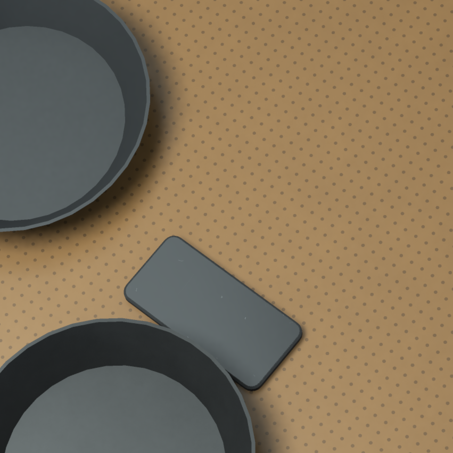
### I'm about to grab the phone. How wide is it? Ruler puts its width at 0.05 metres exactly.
0.05 metres.

